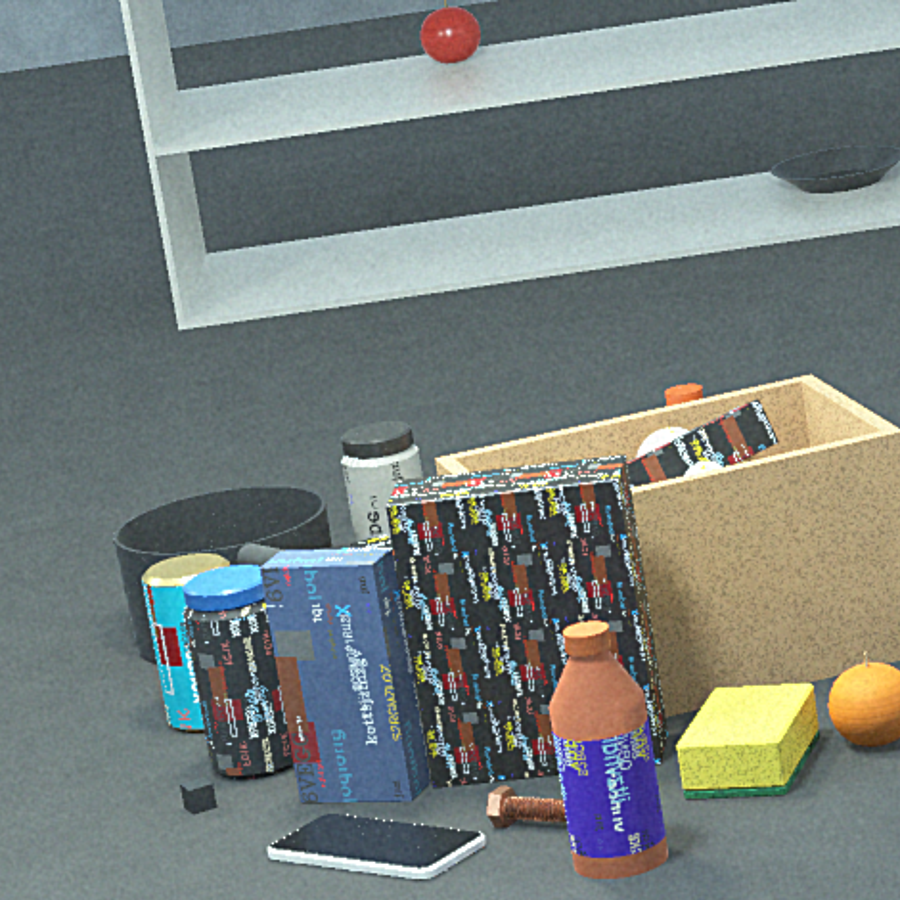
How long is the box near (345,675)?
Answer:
Estimated 18 centimetres.
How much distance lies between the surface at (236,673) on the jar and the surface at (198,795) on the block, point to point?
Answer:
I'd say 9 centimetres.
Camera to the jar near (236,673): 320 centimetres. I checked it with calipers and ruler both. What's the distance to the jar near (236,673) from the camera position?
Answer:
It's 320 centimetres.
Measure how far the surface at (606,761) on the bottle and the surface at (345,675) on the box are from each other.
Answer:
I get 28 centimetres.
